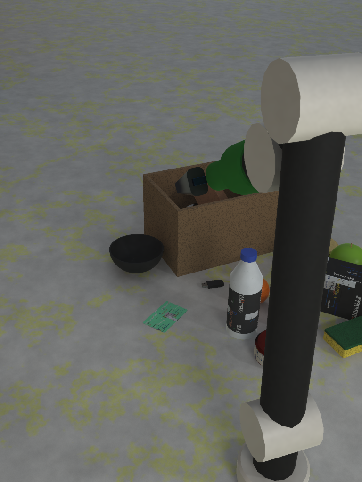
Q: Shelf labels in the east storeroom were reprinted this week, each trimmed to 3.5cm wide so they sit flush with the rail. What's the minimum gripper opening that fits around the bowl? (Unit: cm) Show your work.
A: Distance from the camera ≈ 125.6 cm
Opposite edges: (110, 253), (162, 253)
Apparent size = 162 - 110 = 52 px
Focal length ≈ 540 px
Physical size = distance from the camera × apparent size / focal length = 125.6 × 52 / 540 = 12.1 cm
